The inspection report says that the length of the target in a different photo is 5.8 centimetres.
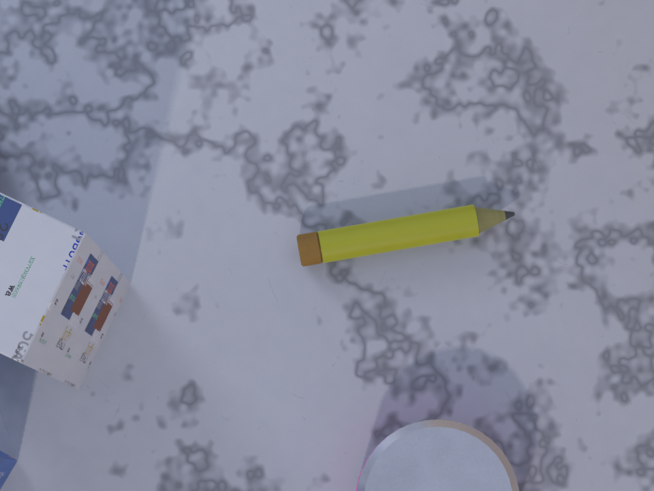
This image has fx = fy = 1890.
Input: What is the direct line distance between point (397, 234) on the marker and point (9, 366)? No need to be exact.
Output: 22 centimetres
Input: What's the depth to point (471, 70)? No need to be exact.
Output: 104 centimetres
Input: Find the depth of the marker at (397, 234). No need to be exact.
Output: 101 centimetres
